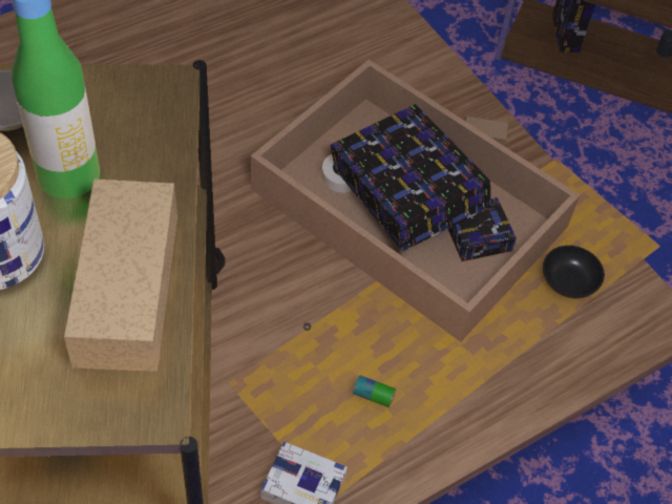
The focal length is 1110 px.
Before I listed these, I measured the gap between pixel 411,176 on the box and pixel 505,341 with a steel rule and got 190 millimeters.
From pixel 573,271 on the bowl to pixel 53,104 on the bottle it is 628 millimeters.
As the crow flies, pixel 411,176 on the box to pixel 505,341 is 190 millimeters.
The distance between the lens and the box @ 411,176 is 1122 millimeters.
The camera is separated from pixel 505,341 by 1103 millimeters.
